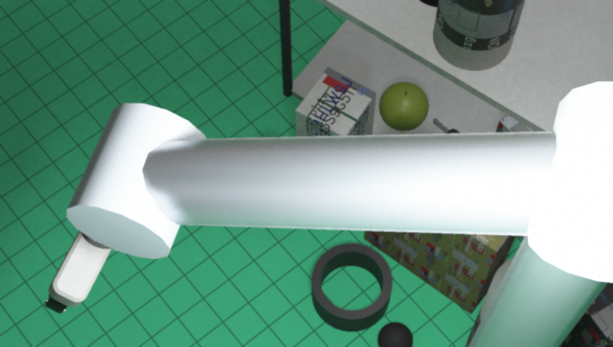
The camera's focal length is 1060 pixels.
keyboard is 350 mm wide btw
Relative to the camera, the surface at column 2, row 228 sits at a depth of 1372 mm.
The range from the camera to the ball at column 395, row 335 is 1261 mm.
